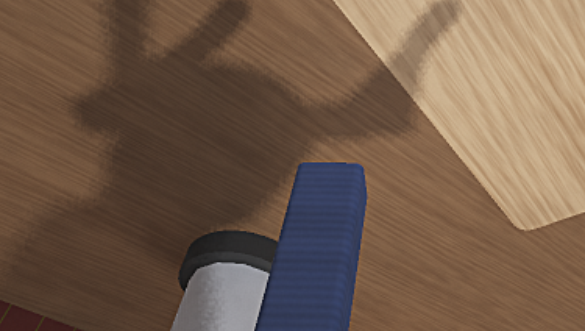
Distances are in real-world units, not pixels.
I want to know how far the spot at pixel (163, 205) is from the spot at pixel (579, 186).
11.5 inches

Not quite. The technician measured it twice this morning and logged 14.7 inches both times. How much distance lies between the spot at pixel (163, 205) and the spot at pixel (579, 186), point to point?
14.7 inches

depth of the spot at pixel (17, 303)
30 inches

